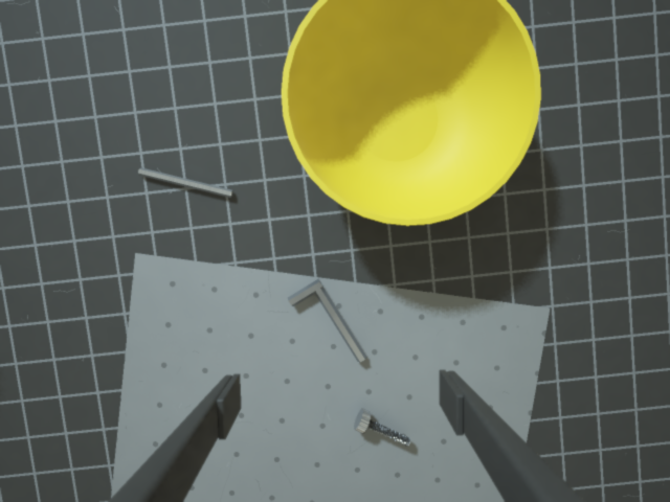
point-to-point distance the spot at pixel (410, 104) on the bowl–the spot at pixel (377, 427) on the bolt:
21.3cm.
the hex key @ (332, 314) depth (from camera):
24.8cm.
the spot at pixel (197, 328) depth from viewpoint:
25.5cm.
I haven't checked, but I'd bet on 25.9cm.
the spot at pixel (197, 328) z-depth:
25.5cm.
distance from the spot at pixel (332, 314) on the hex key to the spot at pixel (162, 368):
12.2cm.
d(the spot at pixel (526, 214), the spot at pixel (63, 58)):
31.8cm.
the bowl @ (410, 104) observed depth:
24.2cm.
